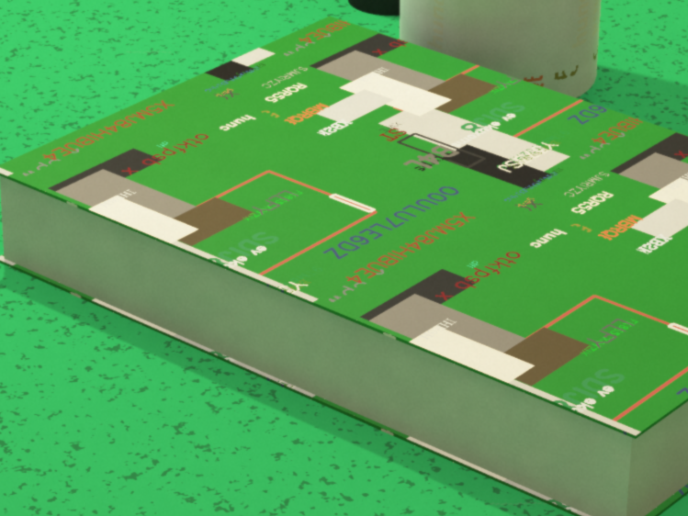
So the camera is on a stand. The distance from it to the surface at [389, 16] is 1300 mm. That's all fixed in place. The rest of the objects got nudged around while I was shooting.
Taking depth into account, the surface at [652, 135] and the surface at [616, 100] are 133 mm apart.
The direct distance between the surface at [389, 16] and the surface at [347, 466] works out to 416 mm.
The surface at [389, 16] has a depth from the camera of 1300 mm.
